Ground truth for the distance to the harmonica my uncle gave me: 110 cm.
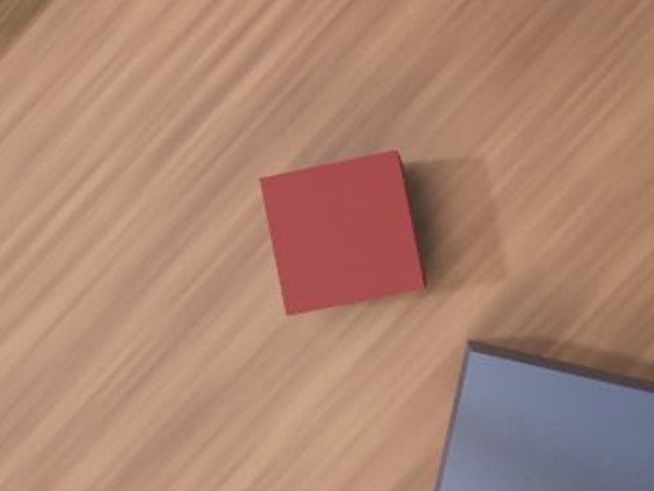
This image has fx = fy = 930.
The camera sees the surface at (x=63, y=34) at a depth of 20.8 cm.
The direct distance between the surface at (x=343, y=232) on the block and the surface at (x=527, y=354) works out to 4.9 cm.
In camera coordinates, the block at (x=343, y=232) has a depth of 17.4 cm.
